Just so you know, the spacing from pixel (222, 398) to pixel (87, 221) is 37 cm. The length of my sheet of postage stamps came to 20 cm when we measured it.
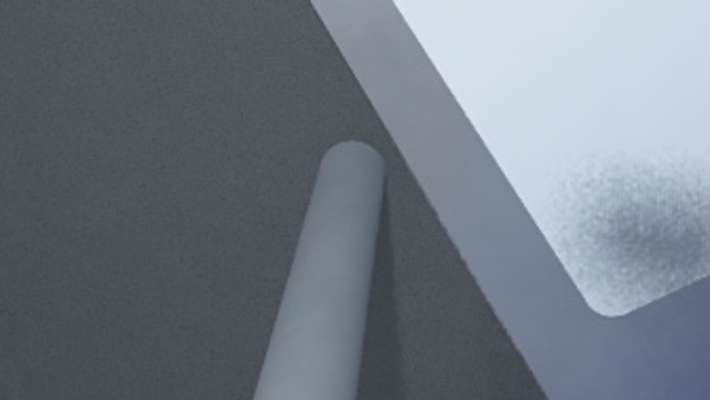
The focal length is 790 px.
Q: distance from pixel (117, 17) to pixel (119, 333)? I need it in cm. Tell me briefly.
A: Straight line: 51 cm.
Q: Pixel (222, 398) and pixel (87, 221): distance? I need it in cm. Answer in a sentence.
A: The stated value is 37 cm.
